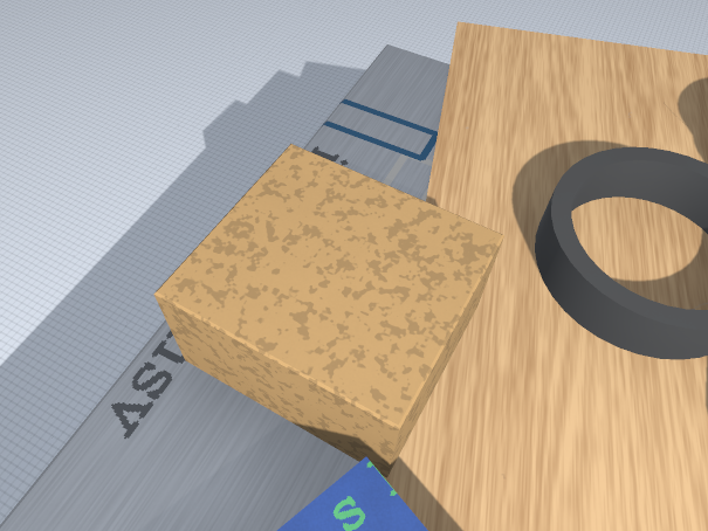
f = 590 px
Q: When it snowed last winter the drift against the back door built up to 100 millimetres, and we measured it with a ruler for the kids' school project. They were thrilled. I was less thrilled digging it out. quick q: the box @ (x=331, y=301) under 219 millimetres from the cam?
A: Yes
